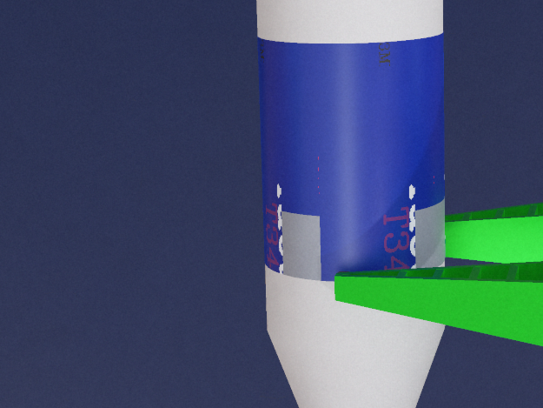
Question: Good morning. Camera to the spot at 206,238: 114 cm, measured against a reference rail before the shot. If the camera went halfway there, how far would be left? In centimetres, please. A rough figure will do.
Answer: 57 cm

